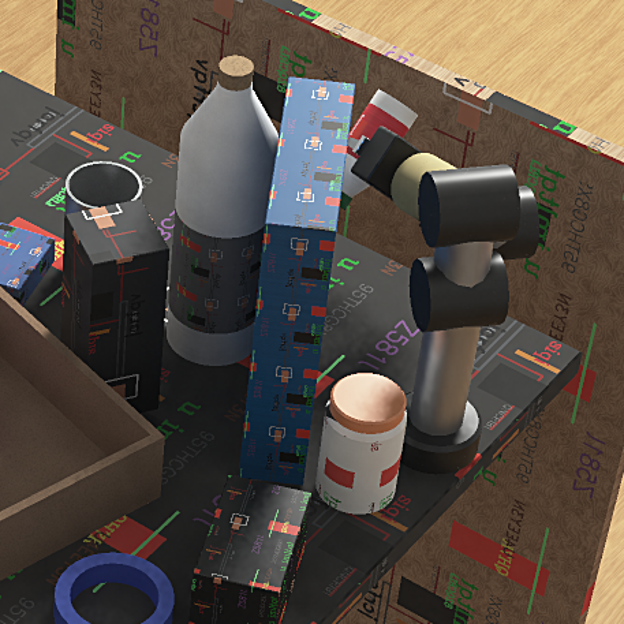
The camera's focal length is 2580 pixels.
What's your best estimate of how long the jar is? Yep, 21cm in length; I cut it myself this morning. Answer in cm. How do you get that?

True size = 21.0 cm (your figure)
There's nothing to calculate: the length is 21.0 cm.
